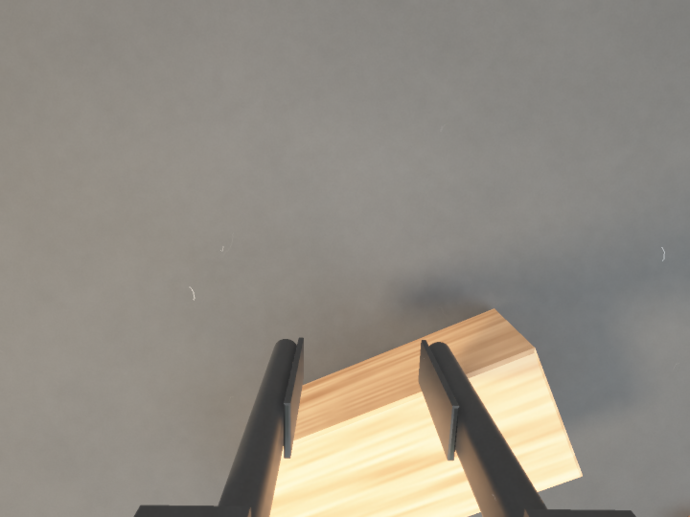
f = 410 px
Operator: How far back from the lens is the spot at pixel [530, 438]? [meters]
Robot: 0.15 meters
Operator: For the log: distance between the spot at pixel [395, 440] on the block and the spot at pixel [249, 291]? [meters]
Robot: 0.088 meters
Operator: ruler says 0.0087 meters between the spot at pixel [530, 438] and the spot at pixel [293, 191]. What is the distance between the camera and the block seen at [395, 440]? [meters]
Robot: 0.151 meters
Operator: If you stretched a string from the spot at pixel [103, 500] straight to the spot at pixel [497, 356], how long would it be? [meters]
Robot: 0.209 meters
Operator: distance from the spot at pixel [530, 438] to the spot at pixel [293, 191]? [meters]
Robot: About 0.133 meters, going by the photo. Is 0.0087 meters a typo?
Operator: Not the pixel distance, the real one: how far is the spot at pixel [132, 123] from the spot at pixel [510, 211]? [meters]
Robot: 0.164 meters
